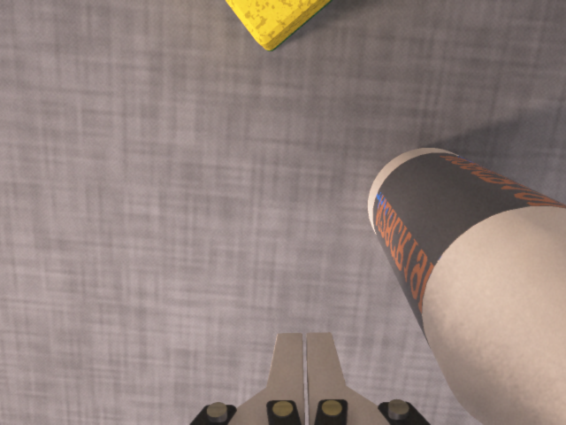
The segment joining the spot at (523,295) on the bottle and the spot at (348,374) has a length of 16 cm.
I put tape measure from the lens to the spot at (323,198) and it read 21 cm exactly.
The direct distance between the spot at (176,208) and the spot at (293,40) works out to 9 cm.
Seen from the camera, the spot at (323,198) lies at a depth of 21 cm.
